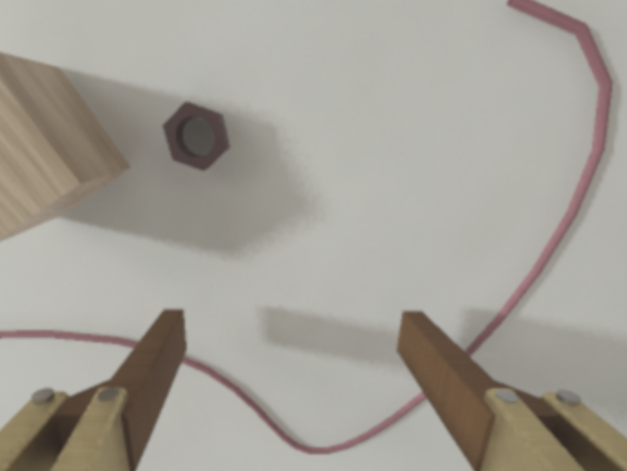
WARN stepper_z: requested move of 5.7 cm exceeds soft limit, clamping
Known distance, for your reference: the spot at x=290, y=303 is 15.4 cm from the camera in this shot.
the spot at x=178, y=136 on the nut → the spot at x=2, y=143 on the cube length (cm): 5
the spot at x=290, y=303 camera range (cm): 15.4
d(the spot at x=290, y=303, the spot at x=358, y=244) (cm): 3.8
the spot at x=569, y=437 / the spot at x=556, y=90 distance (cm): 11.3
